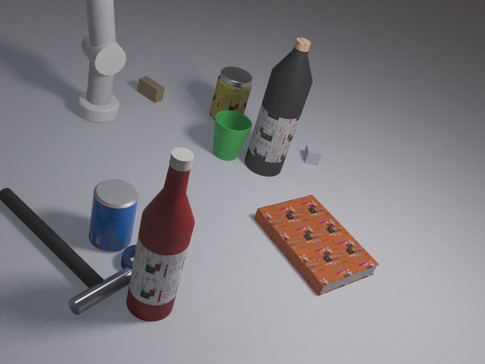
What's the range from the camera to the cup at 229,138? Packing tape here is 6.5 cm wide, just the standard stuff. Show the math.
Actual span ≈ 7.0 cm
Edges: (214, 134), (246, 137)
Apparent span = √((246 − 214)² + (137 − 134)²) = 32 px
Focal length ≈ 560 px
Distance = focal length × actual span ÷ apparent span = 560 × 7.0 ÷ 32 = 122.5 cm
